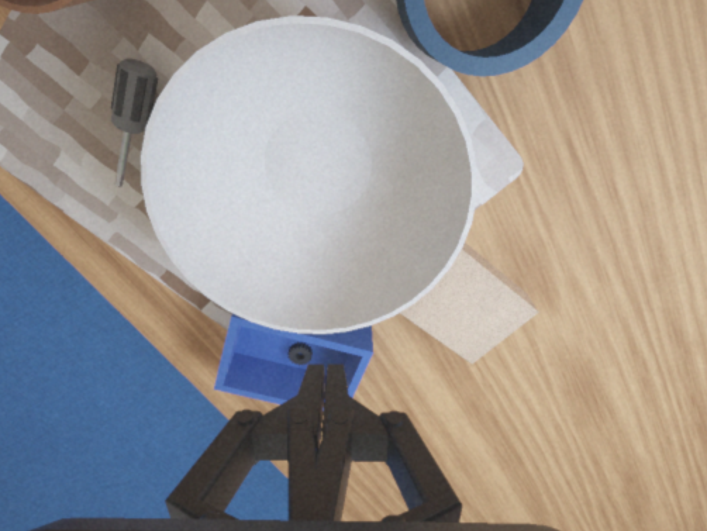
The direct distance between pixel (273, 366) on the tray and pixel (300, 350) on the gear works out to 34 millimetres.
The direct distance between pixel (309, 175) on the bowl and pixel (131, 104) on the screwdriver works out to 123 millimetres.
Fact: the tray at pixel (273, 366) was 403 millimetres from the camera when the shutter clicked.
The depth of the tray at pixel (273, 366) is 403 millimetres.
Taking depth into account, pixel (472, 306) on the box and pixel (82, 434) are 1530 millimetres apart.
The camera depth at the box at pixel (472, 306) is 346 millimetres.
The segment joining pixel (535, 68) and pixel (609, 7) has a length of 52 millimetres.
